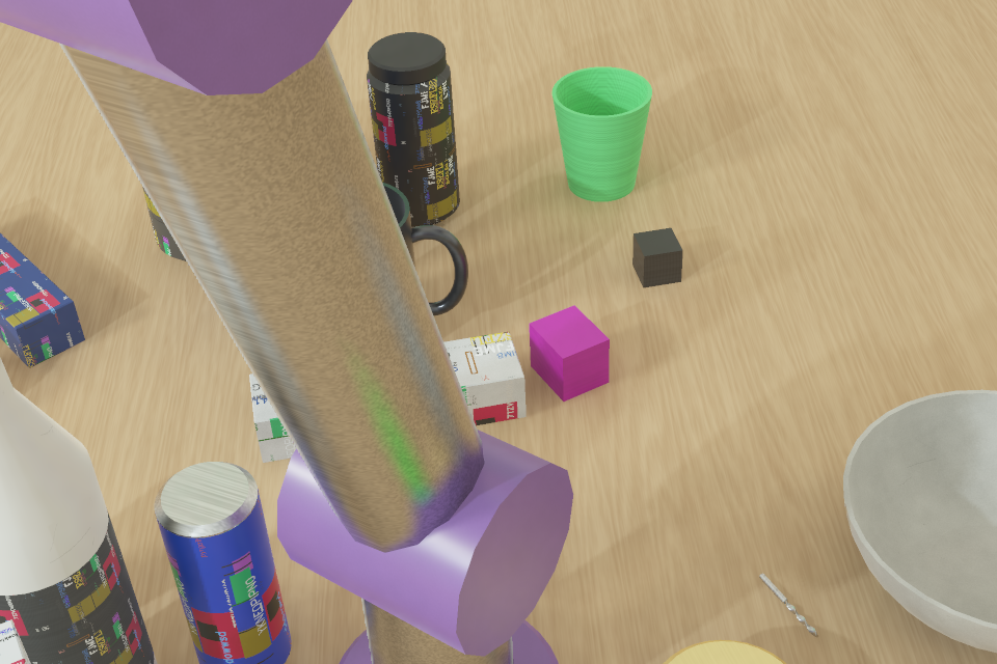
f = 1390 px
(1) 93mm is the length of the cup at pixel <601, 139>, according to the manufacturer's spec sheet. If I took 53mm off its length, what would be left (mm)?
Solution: 40mm.
